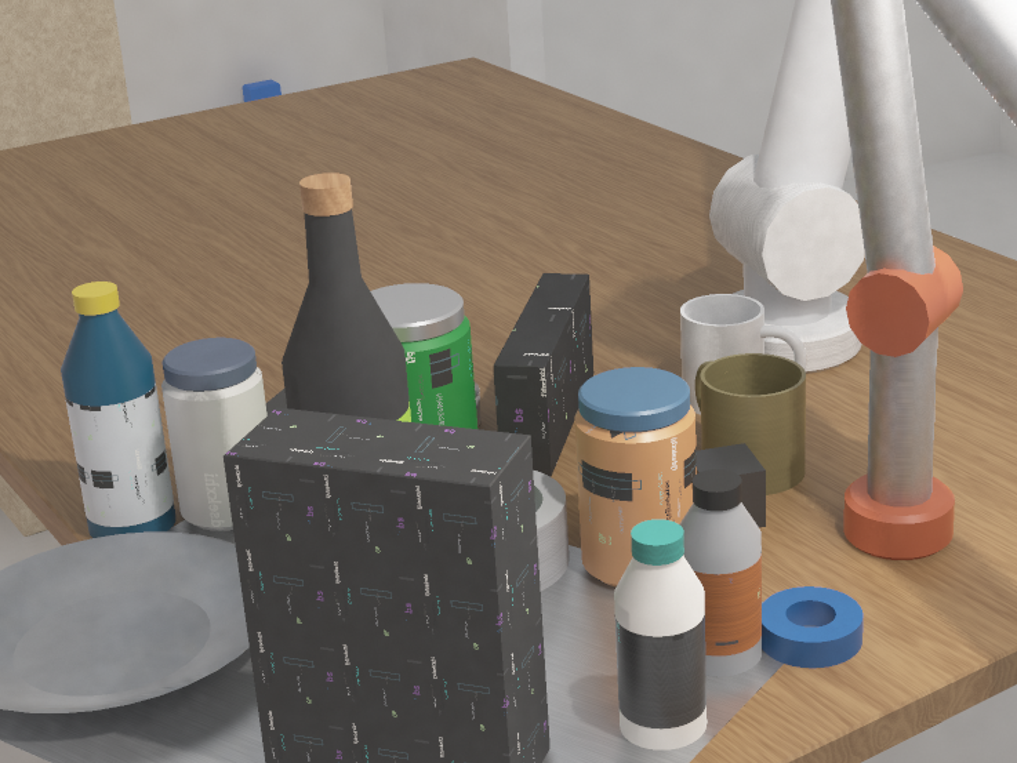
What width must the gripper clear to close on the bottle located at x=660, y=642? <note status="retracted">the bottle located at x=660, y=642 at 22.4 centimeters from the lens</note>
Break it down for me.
Distance ≈ 103.8 cm
Opposite edges: (616, 635), (705, 633)
Span in the image = √((705 − 616)² + (635 − 633)²) = 89 px
Focal length ≈ 1810 px
True span = distance × span in the image / focal length = 103.8 × 89 / 1810 = 5.1 cm
